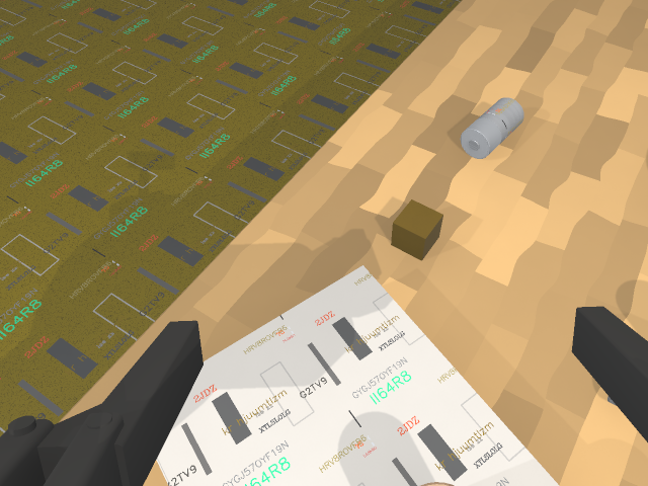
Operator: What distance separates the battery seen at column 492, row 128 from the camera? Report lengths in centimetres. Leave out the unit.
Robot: 38.1
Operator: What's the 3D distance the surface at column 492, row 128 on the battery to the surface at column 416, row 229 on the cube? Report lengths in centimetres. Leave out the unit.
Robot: 11.4
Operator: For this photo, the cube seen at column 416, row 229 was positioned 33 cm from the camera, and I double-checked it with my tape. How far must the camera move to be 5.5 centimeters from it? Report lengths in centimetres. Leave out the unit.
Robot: 27.5
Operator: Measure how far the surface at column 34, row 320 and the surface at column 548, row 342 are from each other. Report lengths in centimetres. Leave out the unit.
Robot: 115.7
